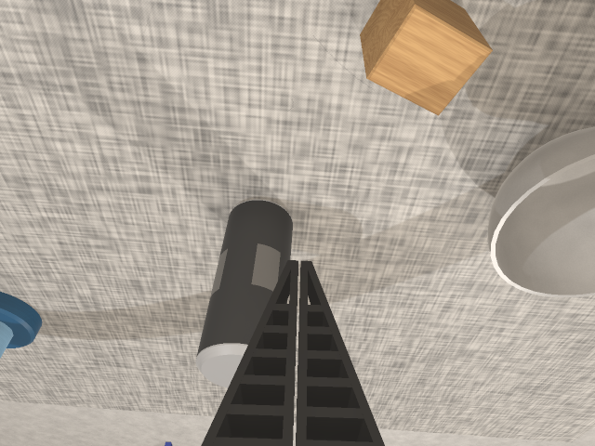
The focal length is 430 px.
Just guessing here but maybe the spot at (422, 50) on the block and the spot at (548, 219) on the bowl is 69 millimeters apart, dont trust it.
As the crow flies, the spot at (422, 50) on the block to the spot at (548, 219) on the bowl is 208 millimeters.
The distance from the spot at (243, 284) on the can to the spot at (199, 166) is 101 millimeters.
